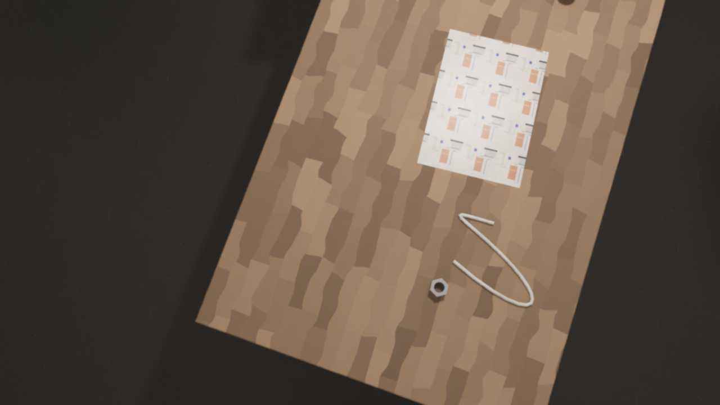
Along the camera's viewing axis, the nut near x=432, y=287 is 140 cm out.
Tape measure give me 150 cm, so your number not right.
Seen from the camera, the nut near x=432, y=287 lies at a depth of 150 cm.
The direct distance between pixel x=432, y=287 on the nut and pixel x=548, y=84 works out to 52 cm.
